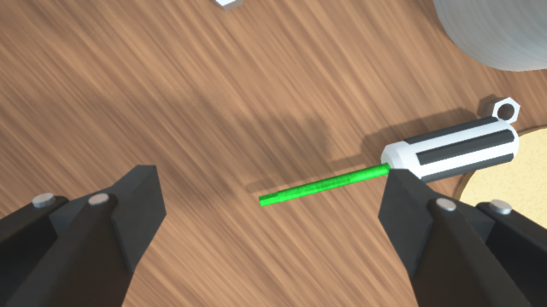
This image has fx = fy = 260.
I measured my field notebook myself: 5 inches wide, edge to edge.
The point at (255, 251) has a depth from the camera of 6 inches.
